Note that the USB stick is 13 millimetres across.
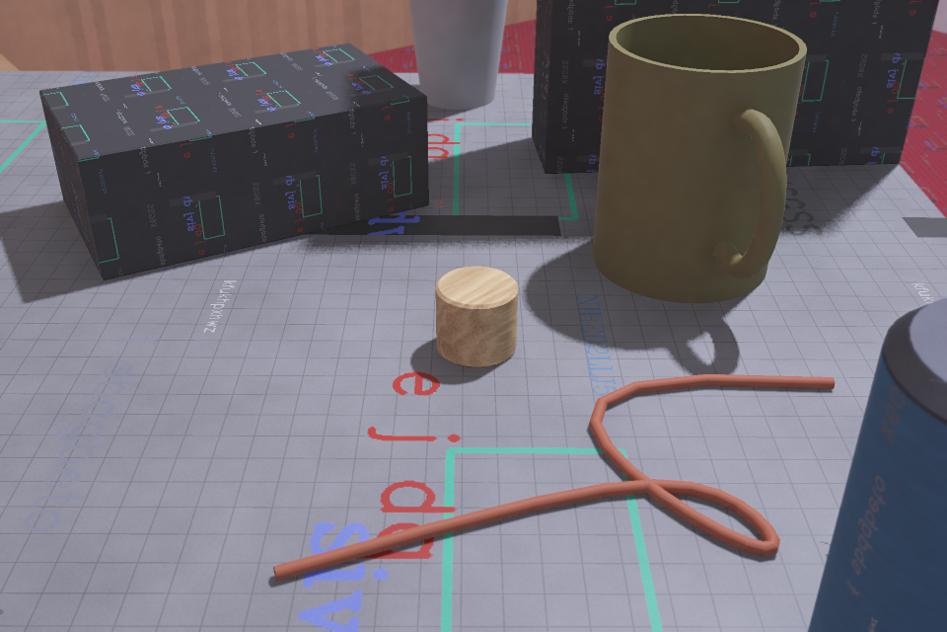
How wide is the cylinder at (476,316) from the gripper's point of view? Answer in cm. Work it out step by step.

Distance ≈ 41.7 cm
Endpoints: (436, 316), (517, 316)
Apparent span = 517 − 436 = 81 px
Focal length ≈ 1030 px
True span = distance × apparent span / focal length = 41.7 × 81 / 1030 = 3.3 cm
